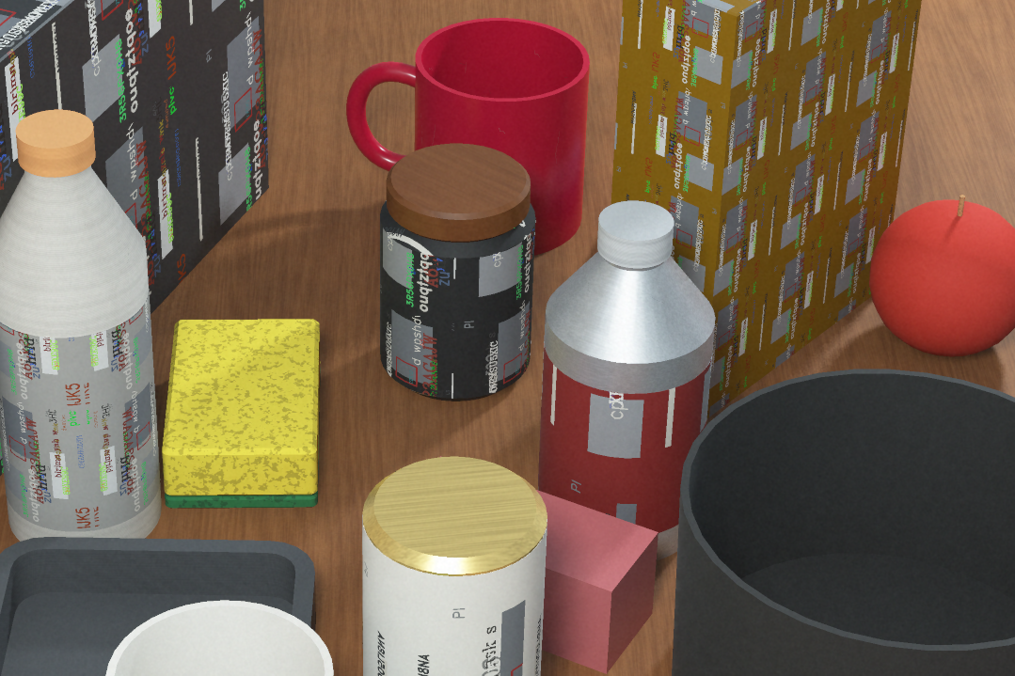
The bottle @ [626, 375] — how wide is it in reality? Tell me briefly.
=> Something like 0.067 metres.
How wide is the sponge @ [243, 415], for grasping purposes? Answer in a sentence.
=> It's about 0.066 metres across.
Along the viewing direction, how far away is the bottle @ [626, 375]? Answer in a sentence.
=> It's about 1.042 metres away.
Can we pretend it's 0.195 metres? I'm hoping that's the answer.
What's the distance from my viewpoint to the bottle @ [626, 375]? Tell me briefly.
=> Around 1.042 metres.
